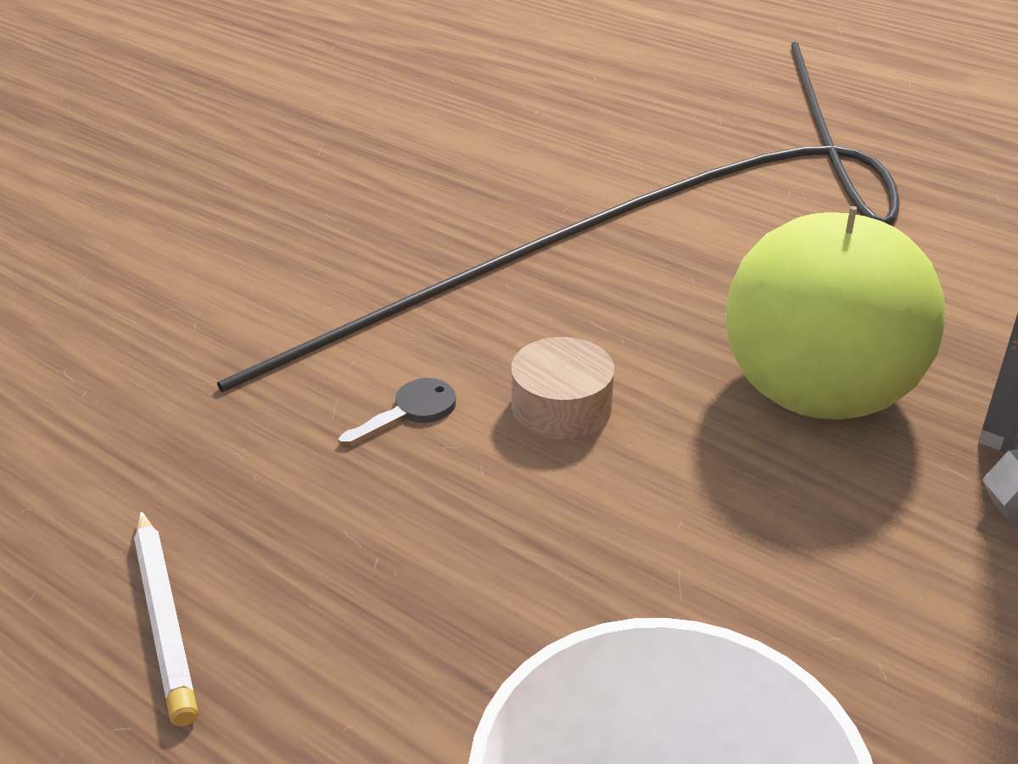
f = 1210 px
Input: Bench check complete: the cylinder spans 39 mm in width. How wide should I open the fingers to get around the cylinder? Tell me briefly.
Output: 39 mm wide.
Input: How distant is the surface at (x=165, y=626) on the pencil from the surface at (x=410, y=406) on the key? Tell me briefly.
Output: It comes to 136 mm.
